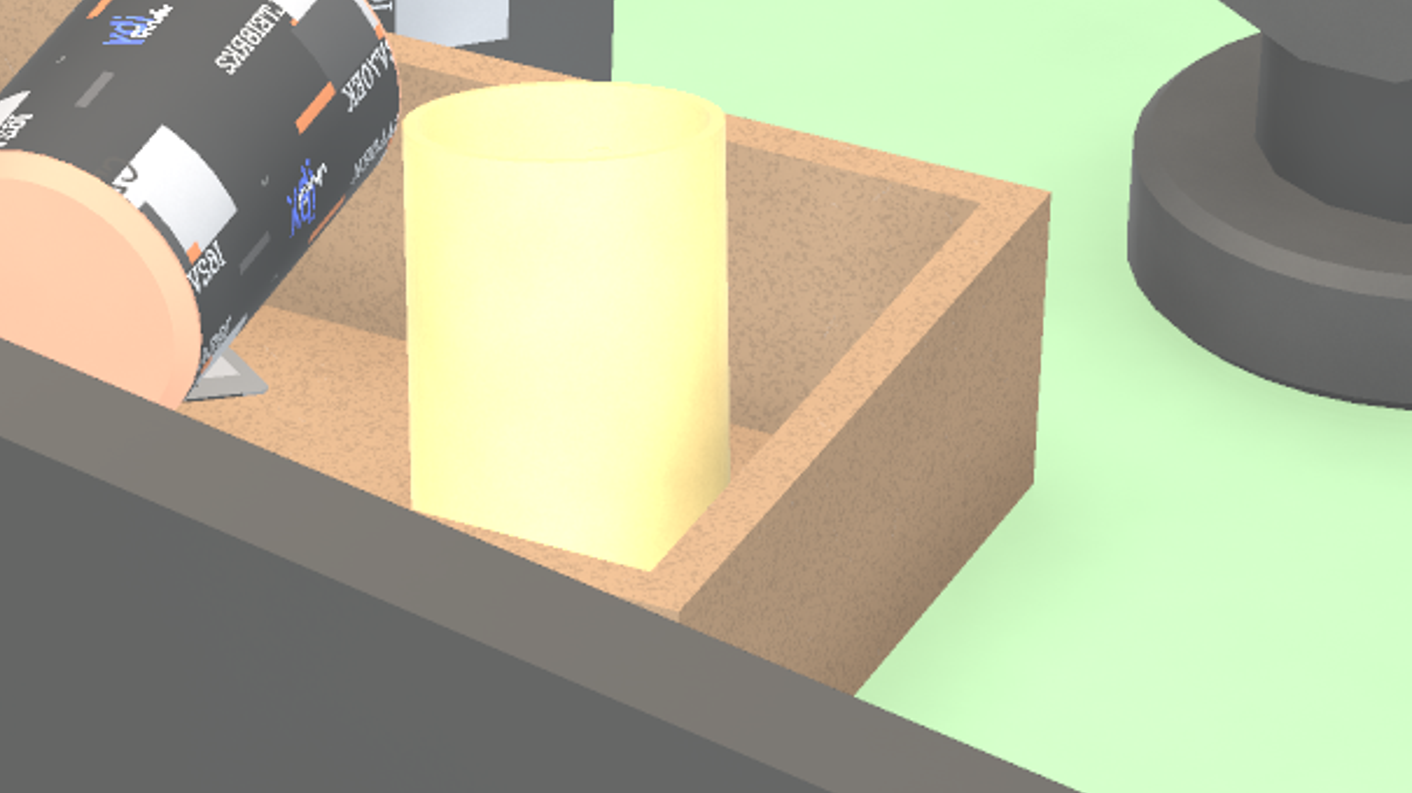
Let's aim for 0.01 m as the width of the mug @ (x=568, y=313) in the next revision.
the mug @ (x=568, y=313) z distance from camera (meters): 2.06
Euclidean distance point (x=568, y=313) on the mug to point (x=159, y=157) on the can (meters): 0.1
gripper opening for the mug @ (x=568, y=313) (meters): 0.07
